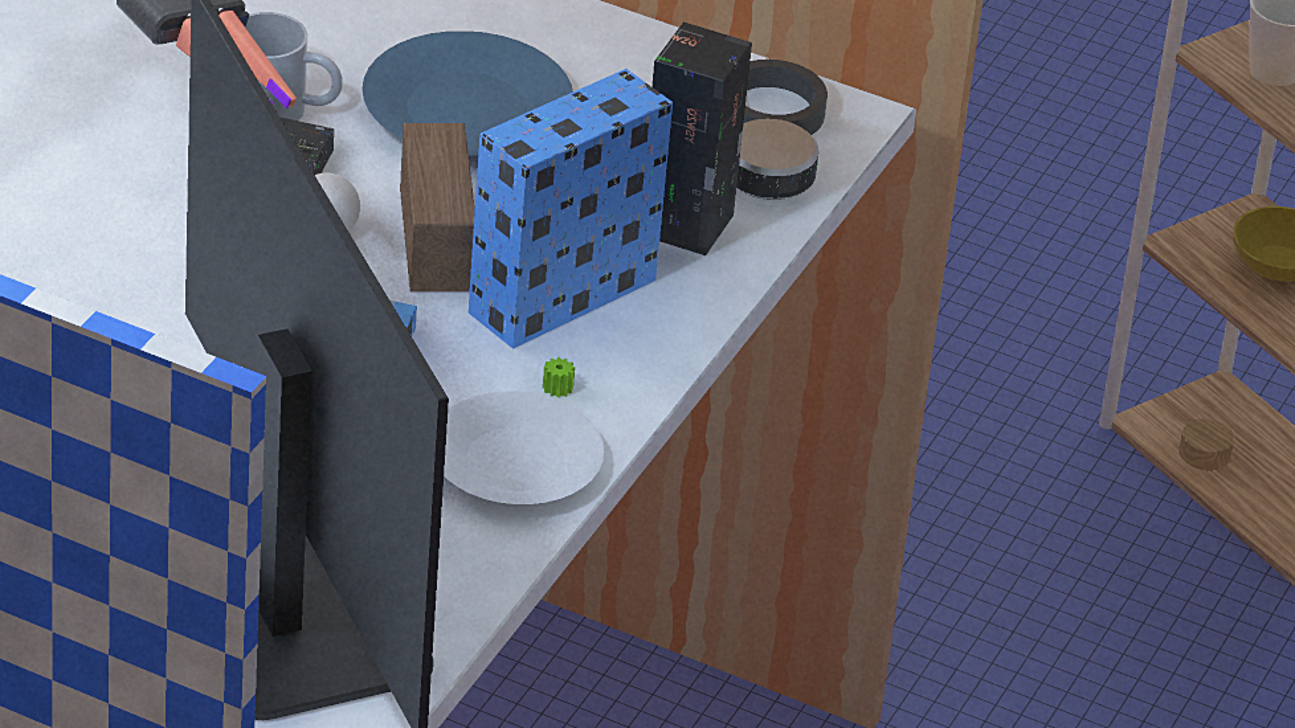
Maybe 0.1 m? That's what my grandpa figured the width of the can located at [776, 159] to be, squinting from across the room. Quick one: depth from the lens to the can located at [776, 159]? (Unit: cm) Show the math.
Actual size ≈ 6.8 cm
Edges: (741, 156), (816, 164)
Size in pixels = sqrt((816 - 741)^2 + (164 - 156)^2) = 75 px
Focal length ≈ 4830 px
Distance from the camera = focal length * actual size / size in pixels = 4830 * 6.8 / 75 = 437.9 cm
